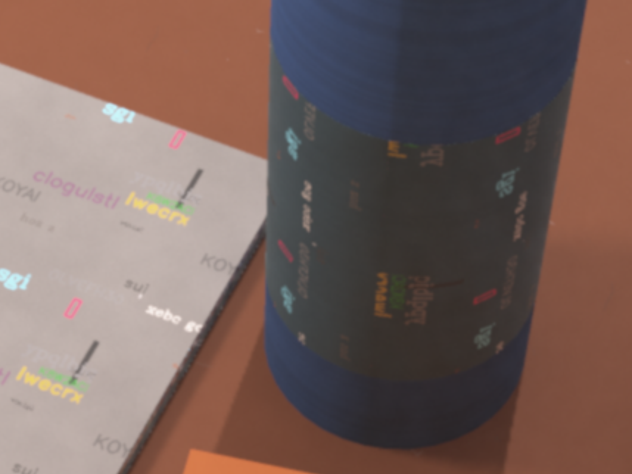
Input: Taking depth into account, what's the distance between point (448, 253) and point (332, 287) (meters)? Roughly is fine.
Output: About 0.04 m, straight-line.
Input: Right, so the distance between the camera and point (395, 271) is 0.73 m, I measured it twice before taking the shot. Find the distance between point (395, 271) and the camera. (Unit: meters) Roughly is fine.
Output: The depth is 0.73 m.
